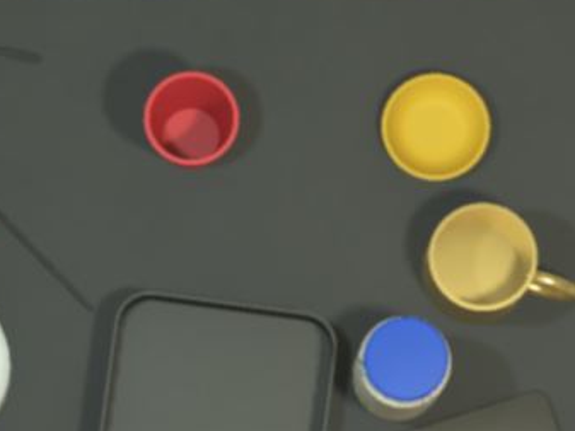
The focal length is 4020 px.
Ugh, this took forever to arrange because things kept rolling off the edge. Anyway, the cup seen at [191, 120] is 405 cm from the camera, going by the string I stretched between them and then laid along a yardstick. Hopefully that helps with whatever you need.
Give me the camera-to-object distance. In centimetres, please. 405
